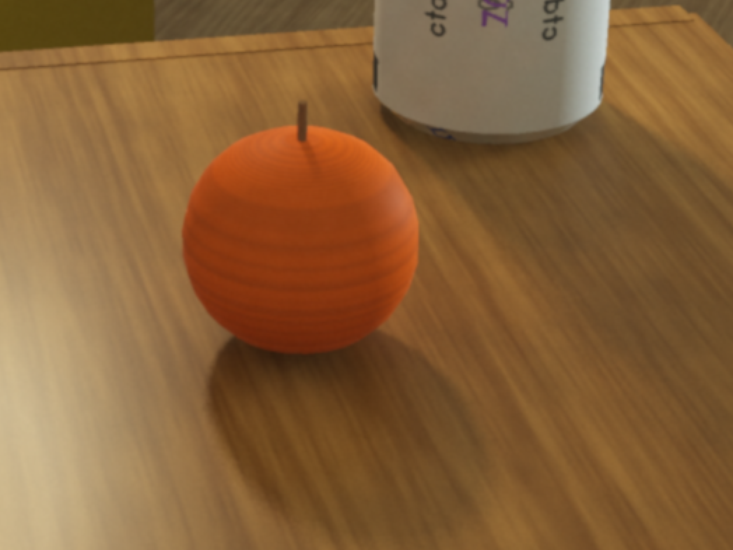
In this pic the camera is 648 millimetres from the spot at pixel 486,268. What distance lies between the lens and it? 648 millimetres
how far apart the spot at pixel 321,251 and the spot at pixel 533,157 approx. 159 millimetres
